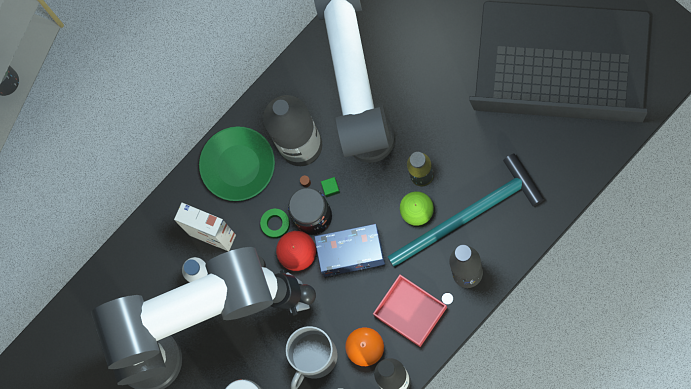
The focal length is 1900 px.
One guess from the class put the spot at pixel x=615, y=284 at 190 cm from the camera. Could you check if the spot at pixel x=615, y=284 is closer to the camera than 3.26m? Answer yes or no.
No.
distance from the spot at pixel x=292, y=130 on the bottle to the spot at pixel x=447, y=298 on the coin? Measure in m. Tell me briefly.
About 0.47m, straight-line.
